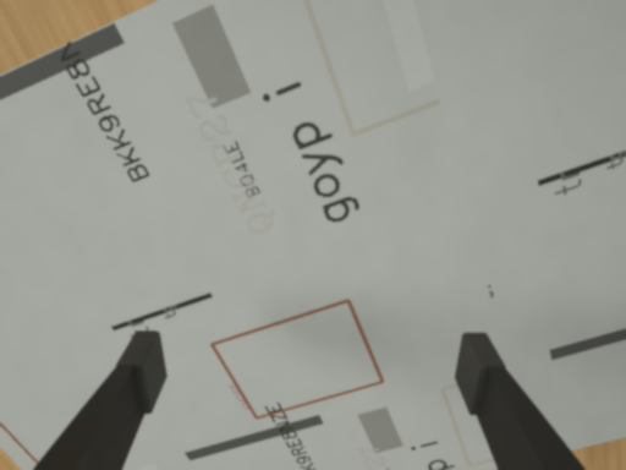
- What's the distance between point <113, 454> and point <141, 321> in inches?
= 2.5
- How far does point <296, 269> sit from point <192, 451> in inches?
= 3.9
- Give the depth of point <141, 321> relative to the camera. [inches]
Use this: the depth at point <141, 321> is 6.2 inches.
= 6.2
